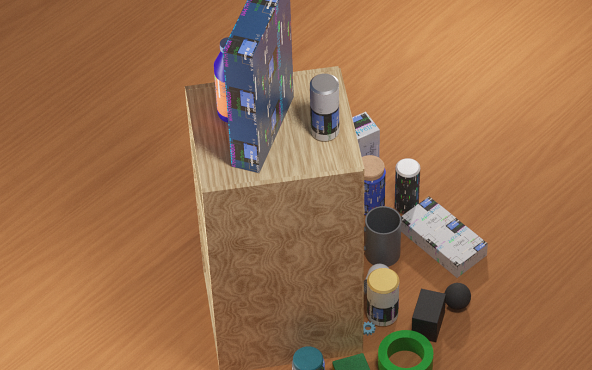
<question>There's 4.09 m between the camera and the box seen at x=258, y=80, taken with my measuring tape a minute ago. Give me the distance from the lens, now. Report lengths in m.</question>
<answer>4.09 m</answer>
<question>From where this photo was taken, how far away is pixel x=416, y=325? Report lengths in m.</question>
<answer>4.83 m</answer>
